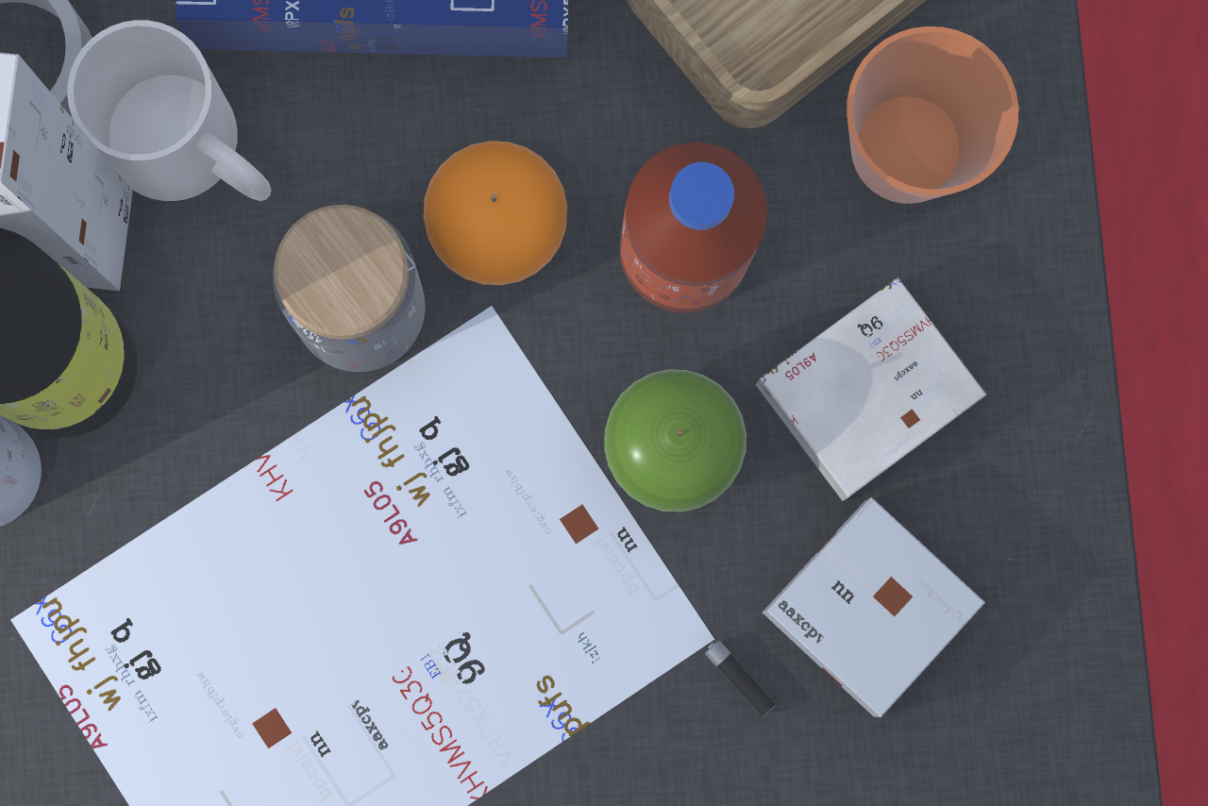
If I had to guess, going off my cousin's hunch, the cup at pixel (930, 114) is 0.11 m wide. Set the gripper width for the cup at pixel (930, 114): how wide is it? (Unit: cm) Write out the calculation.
Distance ≈ 120.5 cm
Edge pixels: (847, 123), (1018, 102)
Span in pixels = sqrt((1018 - 847)^2 + (123 - 102)^2) = 172 px
Focal length ≈ 2380 px
Actual span = distance * span in pixels / focal length = 120.5 * 172 / 2380 = 8.7 cm
